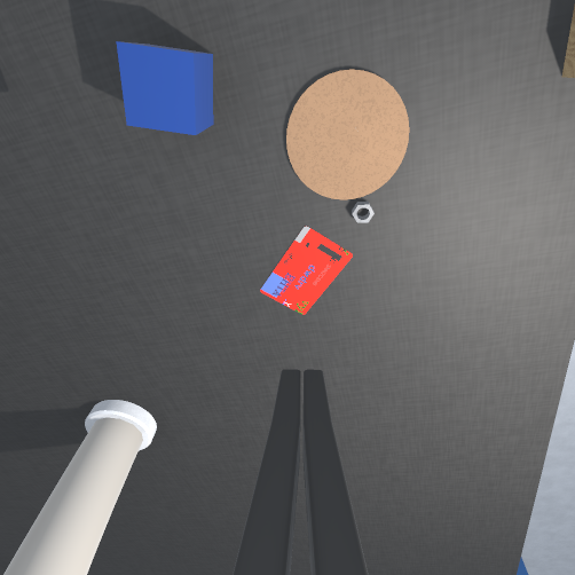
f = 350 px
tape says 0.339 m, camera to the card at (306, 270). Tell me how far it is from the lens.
0.339 m
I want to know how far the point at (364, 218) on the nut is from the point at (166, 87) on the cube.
0.175 m
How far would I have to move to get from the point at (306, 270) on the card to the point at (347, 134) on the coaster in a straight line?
0.126 m
